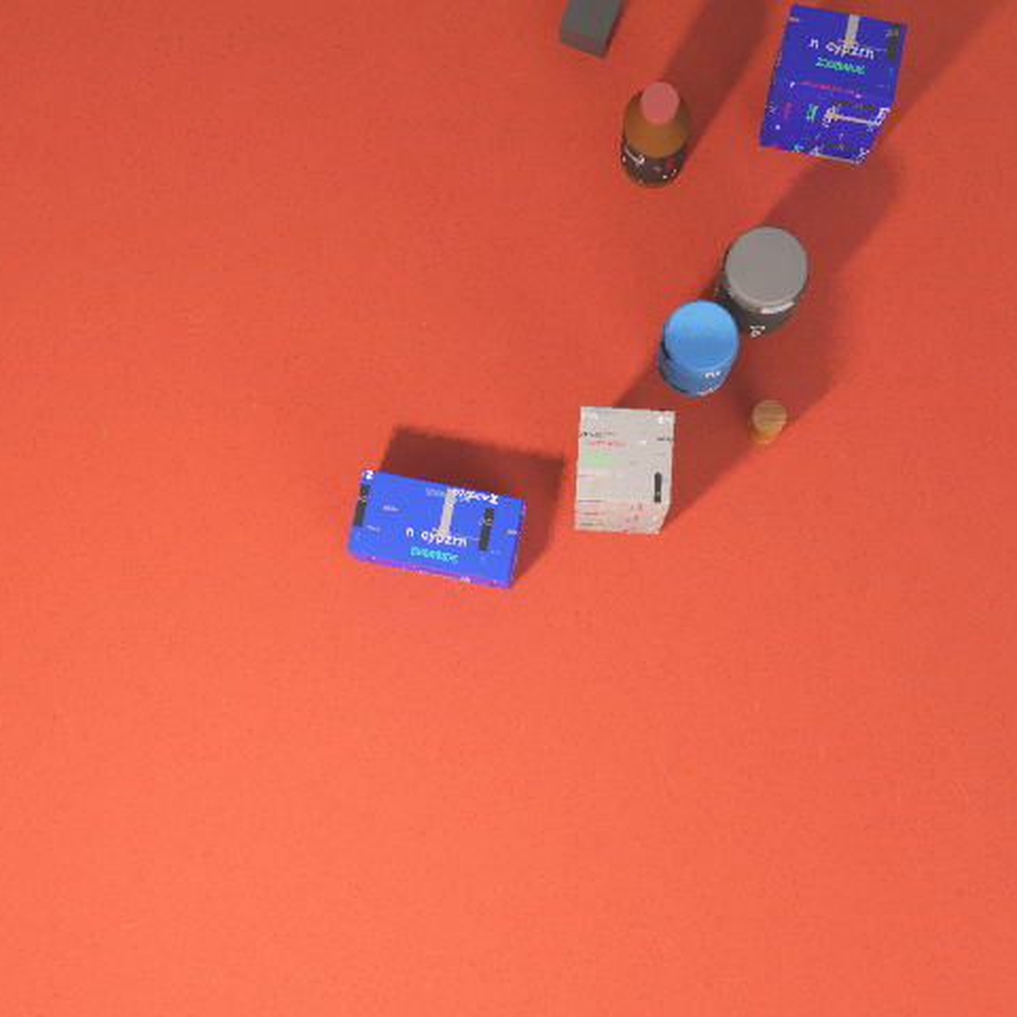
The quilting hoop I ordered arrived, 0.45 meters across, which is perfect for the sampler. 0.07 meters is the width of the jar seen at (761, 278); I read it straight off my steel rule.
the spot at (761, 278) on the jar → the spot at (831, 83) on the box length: 0.17 meters
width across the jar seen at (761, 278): 0.07 meters
